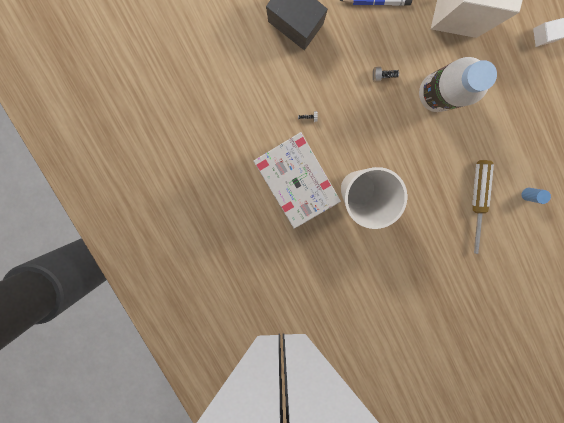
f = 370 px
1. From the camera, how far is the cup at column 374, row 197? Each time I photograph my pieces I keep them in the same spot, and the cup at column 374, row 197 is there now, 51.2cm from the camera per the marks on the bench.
51.2cm
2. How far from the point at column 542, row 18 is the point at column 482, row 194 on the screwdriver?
24.3cm
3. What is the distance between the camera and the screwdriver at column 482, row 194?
50.4cm
